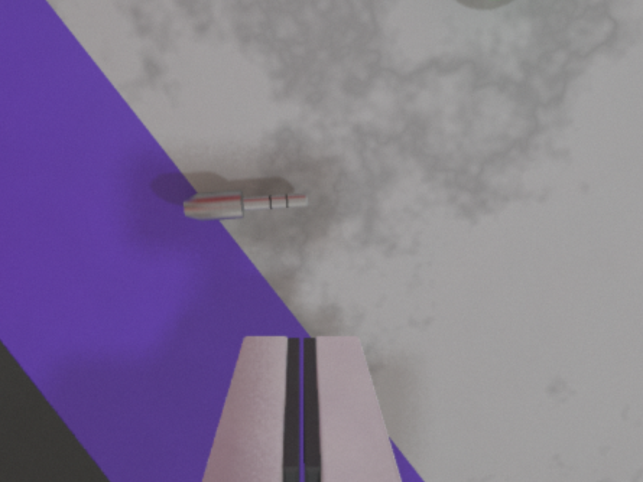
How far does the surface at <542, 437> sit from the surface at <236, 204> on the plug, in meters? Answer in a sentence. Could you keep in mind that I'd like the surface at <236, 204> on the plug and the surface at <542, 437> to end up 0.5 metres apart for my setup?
The Euclidean distance from the surface at <236, 204> on the plug to the surface at <542, 437> measures 0.205 metres.
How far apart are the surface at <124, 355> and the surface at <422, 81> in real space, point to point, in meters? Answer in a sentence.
In the real scene, the surface at <124, 355> and the surface at <422, 81> are separated by 0.197 metres, point to point.
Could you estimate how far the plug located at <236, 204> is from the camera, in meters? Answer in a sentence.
The plug located at <236, 204> has a depth from the camera of 0.276 metres.
